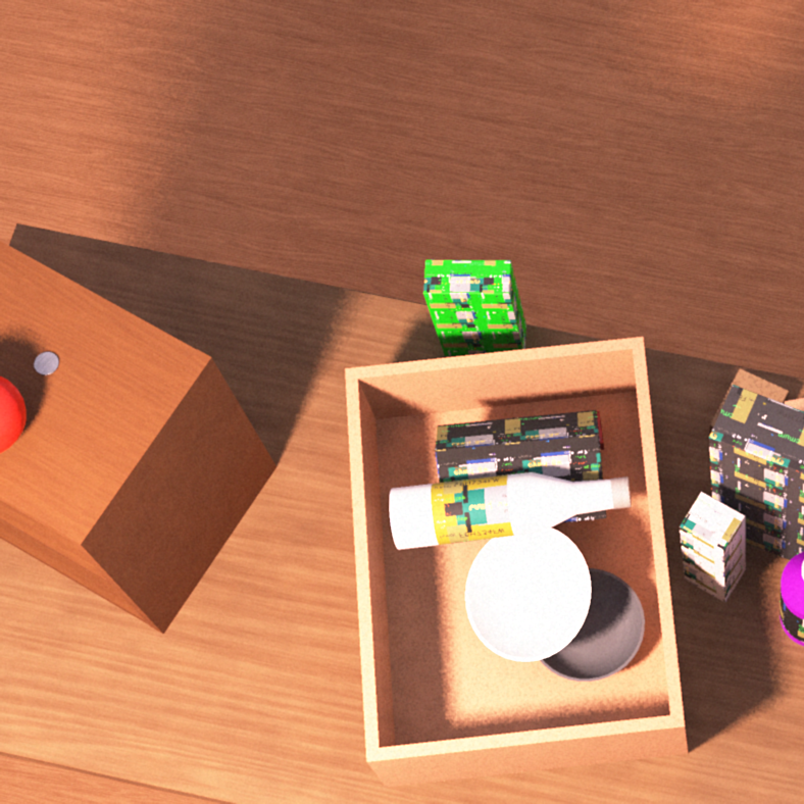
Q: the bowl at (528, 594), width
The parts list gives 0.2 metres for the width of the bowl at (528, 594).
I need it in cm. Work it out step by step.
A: Real size ≈ 20.0 cm (given)
There's nothing to calculate: the width is 20.0 cm.
